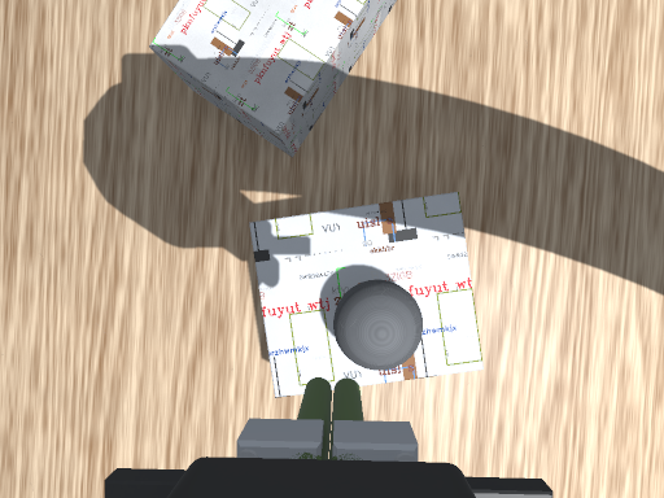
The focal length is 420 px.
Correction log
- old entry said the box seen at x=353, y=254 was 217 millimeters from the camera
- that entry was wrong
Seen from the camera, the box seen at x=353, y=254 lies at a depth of 295 millimeters.
